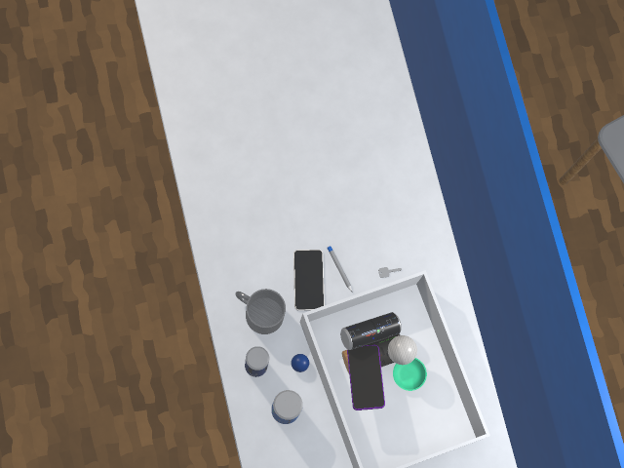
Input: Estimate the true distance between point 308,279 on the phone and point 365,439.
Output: 0.4 m
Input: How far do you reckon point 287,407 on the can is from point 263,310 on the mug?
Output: 0.27 m
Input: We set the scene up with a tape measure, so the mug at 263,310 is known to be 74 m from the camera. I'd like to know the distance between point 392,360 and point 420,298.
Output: 0.21 m
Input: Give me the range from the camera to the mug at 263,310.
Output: Roughly 2.99 m. The 74 m figure must have the wrong number or unit.
